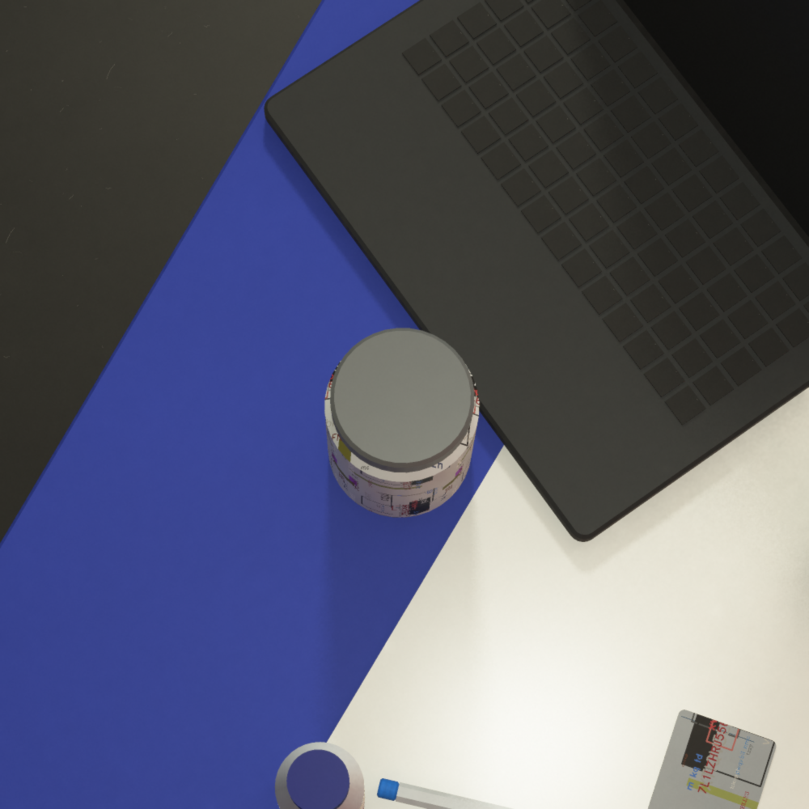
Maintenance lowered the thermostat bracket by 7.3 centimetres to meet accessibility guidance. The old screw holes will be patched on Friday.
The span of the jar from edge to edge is 7.6 centimetres.
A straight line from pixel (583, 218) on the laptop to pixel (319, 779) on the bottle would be 35.9 centimetres long.
